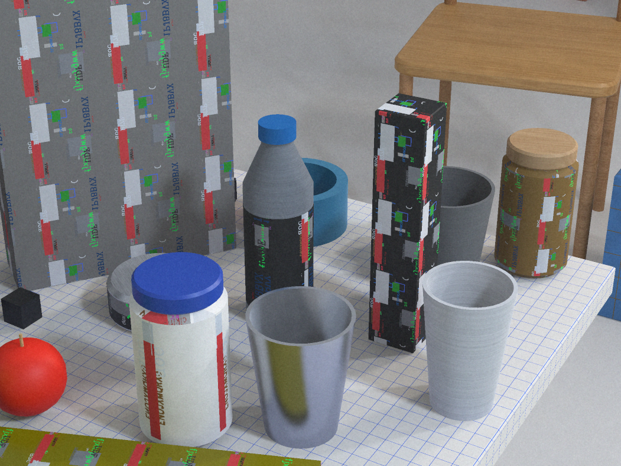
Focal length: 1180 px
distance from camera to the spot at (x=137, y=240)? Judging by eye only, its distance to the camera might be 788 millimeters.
1059 millimeters
